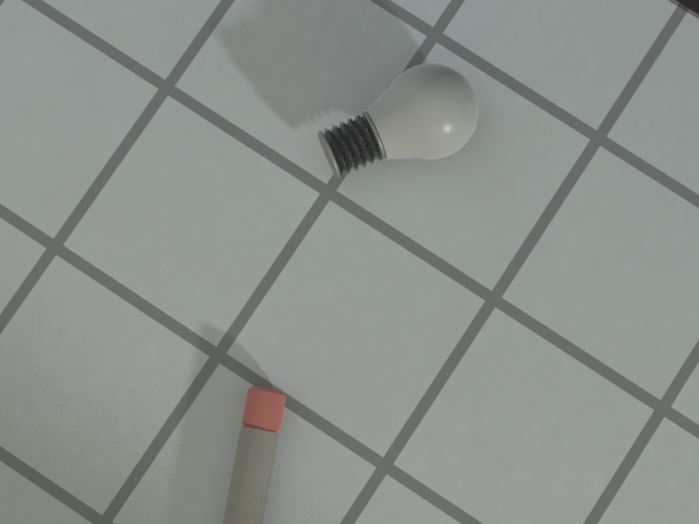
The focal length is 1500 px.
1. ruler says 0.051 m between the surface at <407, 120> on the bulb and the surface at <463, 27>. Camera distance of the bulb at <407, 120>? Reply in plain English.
The depth is 0.463 m.
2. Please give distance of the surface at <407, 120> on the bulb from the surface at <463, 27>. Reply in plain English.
No need to estimate: it's 0.051 m.
